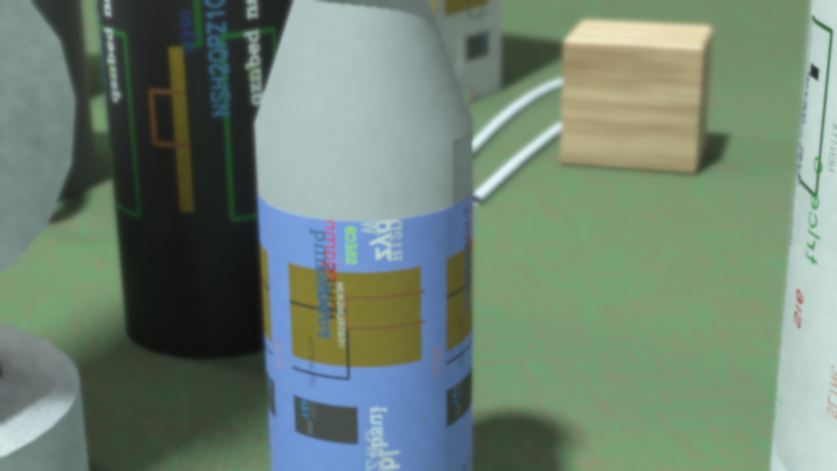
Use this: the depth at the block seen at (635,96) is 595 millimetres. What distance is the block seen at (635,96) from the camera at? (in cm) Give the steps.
Distance from the camera ≈ 59.5 cm (given)
No estimate is needed, so the answer is 59.5 cm.
